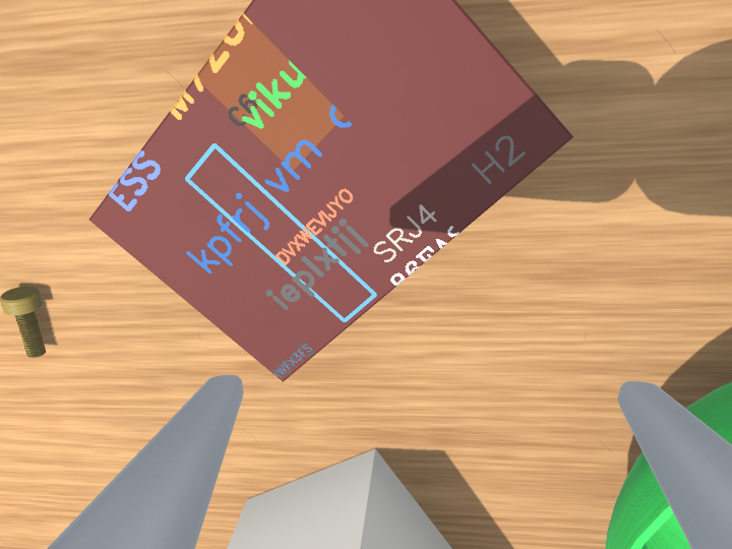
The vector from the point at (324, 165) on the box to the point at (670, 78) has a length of 117 mm.
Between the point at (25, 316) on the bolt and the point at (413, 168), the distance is 189 mm.
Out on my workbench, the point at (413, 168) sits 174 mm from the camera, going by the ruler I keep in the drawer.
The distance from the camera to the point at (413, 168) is 174 mm.
